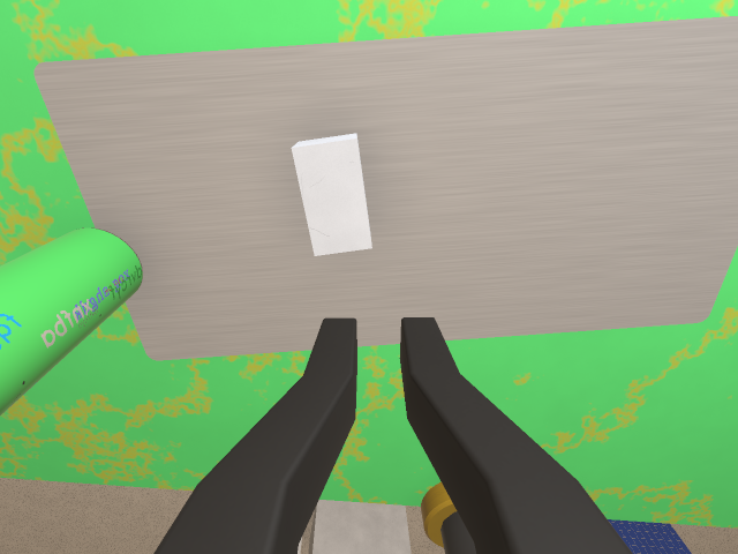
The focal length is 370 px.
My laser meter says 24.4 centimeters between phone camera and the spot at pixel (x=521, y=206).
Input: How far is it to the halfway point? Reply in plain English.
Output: That would be 12.2 centimeters.
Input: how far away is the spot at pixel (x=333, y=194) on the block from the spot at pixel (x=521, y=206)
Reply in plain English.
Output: In the real scene, the spot at pixel (x=333, y=194) on the block and the spot at pixel (x=521, y=206) are separated by 12.5 centimeters, point to point.
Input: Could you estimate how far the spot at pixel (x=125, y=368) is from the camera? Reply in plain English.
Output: The range from the camera to the spot at pixel (x=125, y=368) is 29.4 centimeters.
